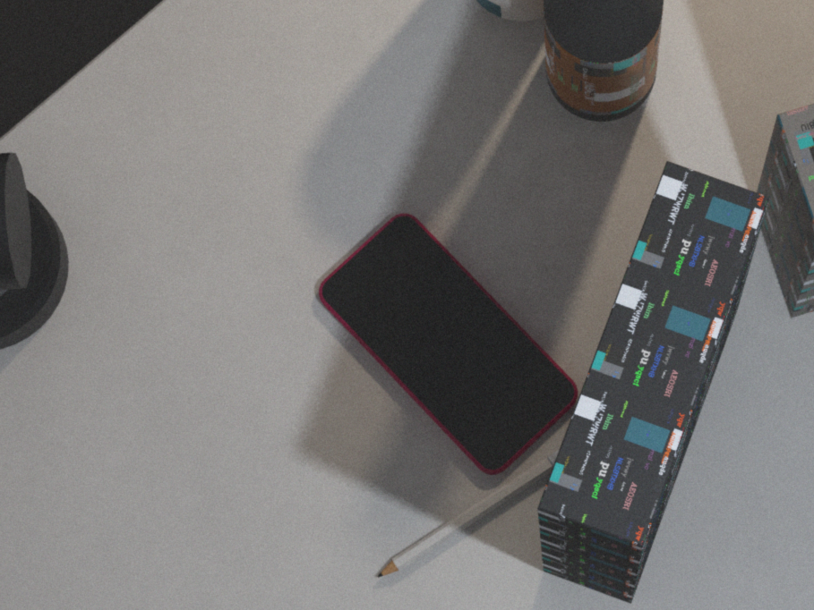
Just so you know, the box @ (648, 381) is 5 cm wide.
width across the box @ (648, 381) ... 5 cm
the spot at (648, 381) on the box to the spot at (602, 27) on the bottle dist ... 21 cm
